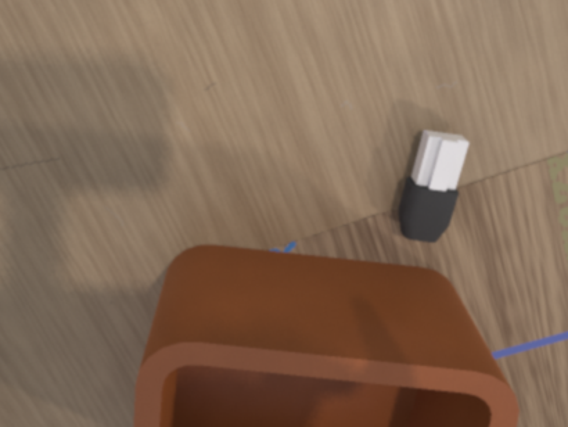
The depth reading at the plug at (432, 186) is 18.6 cm.
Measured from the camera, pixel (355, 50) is 18.2 cm away.
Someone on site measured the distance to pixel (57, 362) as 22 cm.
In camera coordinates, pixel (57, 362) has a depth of 22 cm.
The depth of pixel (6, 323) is 21.3 cm.
